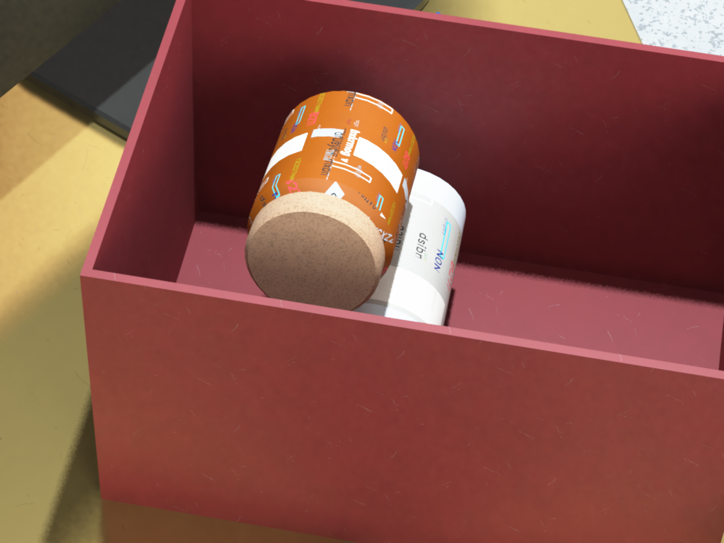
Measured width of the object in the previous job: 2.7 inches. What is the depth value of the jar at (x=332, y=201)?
40.2 inches
